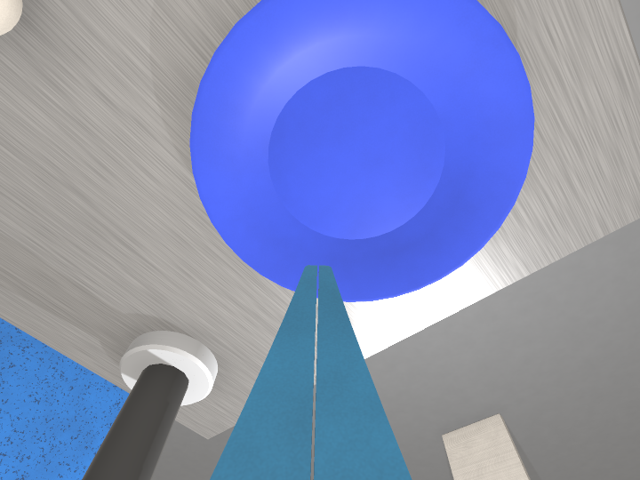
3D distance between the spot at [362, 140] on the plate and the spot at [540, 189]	0.133 m
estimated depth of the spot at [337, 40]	0.19 m
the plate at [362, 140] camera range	0.223 m
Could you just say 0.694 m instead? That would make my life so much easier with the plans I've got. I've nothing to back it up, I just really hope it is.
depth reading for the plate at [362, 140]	0.223 m
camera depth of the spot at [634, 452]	1.859 m
